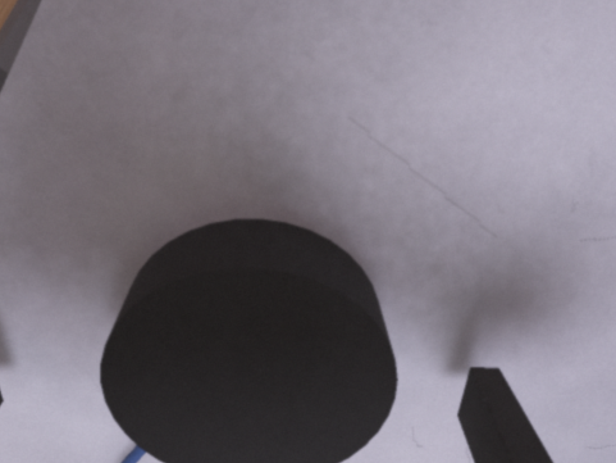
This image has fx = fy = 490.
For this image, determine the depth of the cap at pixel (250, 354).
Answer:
~92 mm.
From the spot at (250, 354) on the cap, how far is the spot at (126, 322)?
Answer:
~23 mm.
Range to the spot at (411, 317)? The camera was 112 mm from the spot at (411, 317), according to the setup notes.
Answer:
112 mm.
